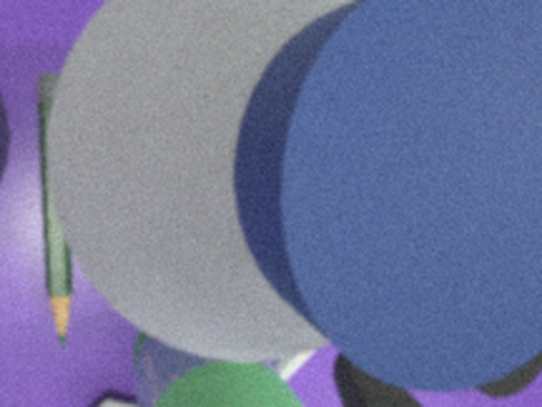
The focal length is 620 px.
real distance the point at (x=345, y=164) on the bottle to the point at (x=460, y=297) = 0.5 inches
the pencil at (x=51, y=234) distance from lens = 7.6 inches
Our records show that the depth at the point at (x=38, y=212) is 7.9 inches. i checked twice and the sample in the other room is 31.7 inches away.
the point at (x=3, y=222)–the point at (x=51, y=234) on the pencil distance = 0.8 inches
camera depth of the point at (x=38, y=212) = 7.9 inches
